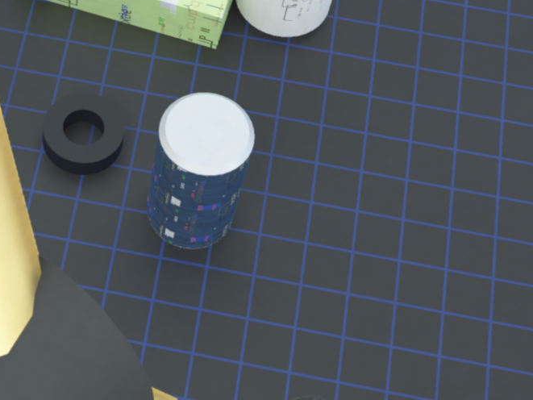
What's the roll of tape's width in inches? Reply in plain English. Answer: About 2.4 in.
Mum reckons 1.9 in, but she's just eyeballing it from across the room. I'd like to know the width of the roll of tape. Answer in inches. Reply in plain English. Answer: That'd be about 2.4 in.
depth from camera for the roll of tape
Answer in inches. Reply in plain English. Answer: 45.2 in.
